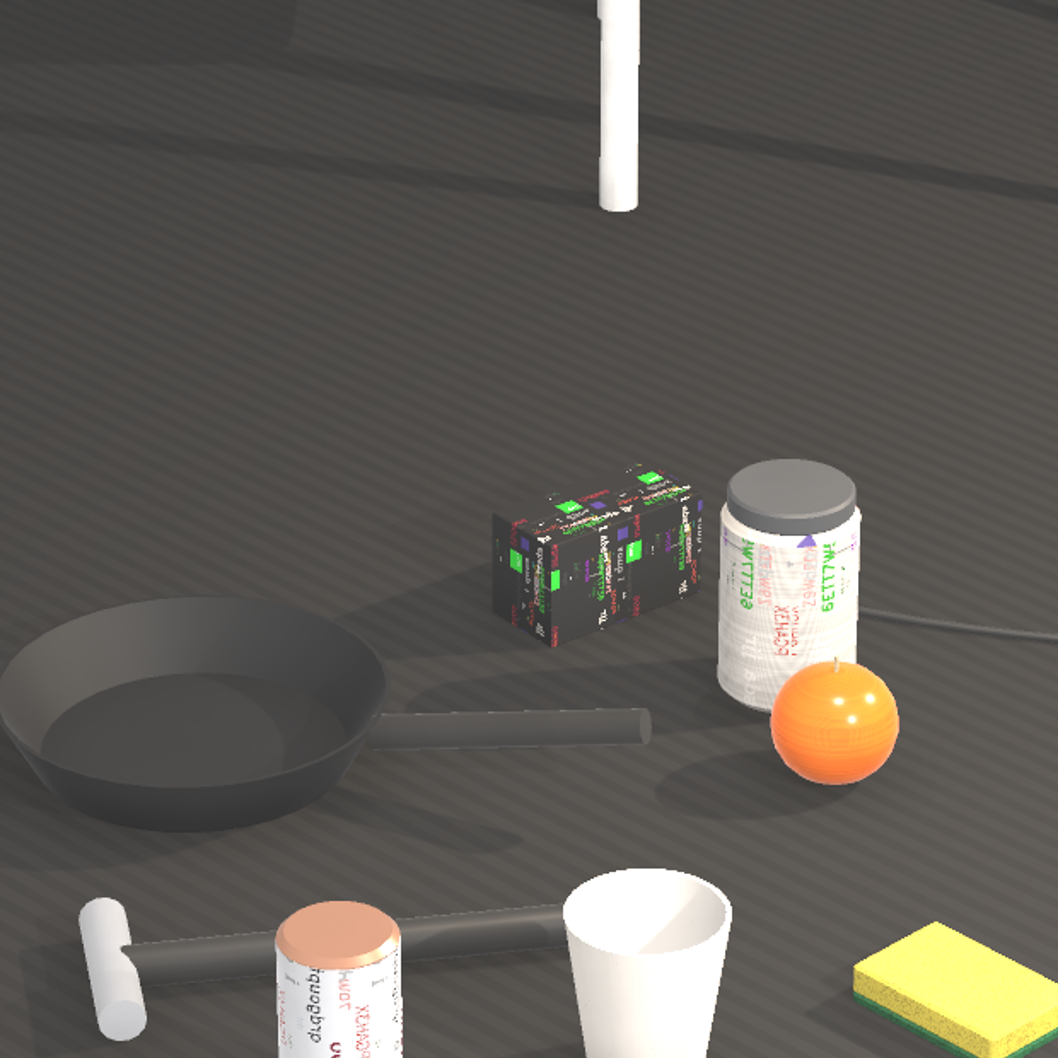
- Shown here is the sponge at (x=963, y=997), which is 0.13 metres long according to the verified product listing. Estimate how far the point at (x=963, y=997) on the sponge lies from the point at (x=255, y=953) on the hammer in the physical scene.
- About 0.47 metres
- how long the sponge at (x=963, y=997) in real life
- 0.13 metres
